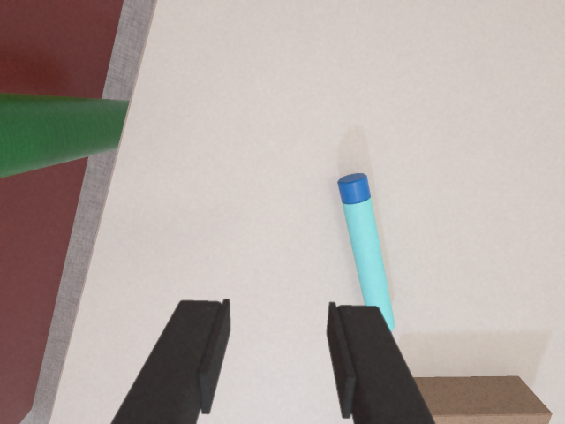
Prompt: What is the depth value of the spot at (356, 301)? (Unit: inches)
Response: 8.9 inches

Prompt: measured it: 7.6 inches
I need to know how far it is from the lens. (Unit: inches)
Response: 7.6 inches

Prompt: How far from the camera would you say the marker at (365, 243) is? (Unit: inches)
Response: 6.4 inches

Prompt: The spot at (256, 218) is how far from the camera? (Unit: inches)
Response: 6.8 inches

